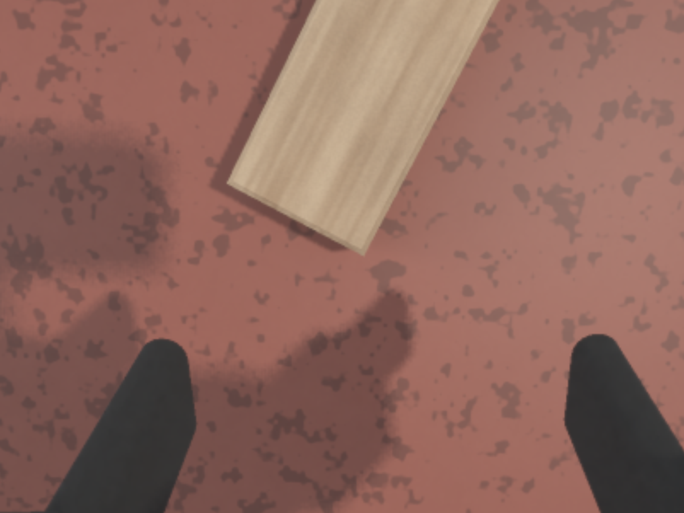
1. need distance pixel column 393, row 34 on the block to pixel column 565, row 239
Approximately 81 mm.
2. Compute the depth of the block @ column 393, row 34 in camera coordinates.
Close to 194 mm.
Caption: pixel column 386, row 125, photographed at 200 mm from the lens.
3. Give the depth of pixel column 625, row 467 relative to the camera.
102 mm from the camera.
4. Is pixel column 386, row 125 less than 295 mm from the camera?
yes
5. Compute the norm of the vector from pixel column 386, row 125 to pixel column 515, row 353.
Straight line: 85 mm.
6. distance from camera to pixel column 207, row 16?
Depth: 231 mm.
